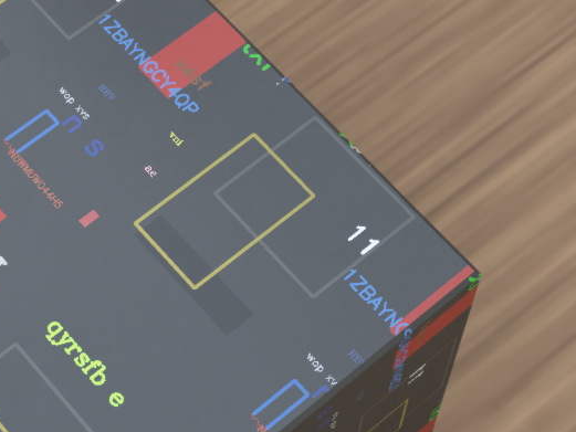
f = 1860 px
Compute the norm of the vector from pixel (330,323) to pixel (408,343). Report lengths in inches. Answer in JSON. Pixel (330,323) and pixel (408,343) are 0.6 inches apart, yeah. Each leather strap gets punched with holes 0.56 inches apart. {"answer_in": 0.6}
